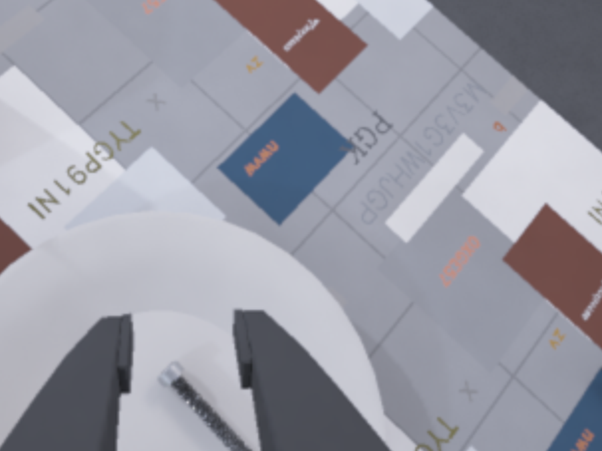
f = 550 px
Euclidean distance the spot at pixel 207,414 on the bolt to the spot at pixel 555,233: 166mm
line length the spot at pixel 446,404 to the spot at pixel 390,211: 76mm
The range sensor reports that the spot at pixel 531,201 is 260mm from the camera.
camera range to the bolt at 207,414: 175mm
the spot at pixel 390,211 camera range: 236mm
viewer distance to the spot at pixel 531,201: 260mm
